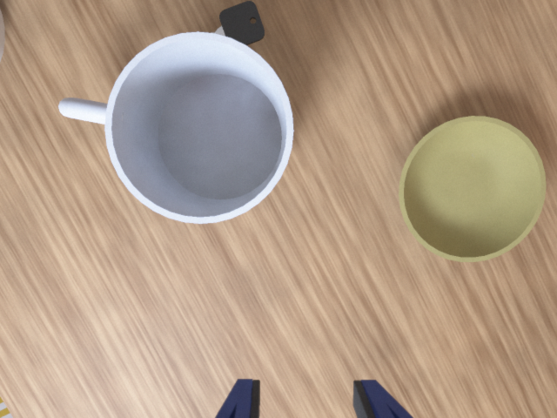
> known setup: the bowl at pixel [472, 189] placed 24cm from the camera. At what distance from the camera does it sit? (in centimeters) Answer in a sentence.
The range from the camera to the bowl at pixel [472, 189] is 24cm.
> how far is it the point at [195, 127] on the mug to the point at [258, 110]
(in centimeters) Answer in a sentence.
Measured point to point, the point at [195, 127] on the mug and the point at [258, 110] are 3.5cm apart.
